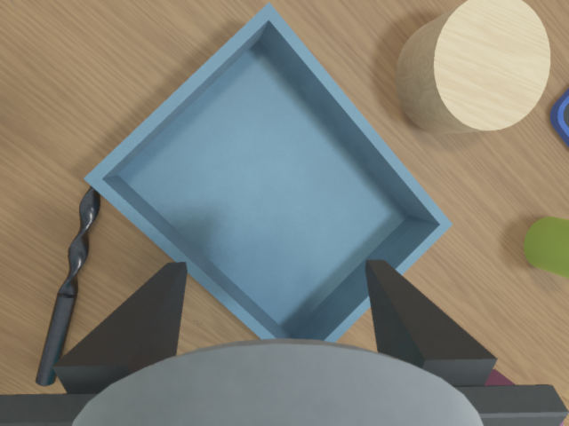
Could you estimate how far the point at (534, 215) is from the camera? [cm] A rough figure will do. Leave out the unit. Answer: 24
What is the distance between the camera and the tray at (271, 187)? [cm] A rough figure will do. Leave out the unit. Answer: 20
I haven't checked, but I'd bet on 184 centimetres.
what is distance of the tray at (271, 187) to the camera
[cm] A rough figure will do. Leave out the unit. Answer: 20
